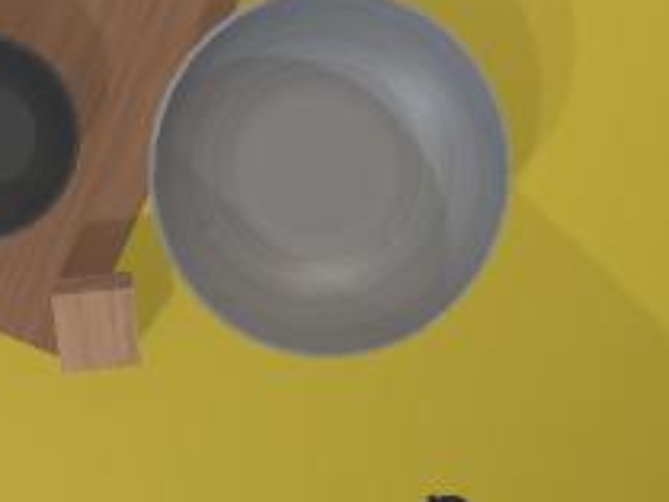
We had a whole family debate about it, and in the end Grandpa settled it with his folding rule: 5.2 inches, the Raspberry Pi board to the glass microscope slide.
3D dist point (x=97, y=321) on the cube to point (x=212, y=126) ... 5 inches
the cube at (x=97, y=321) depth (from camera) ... 16 inches
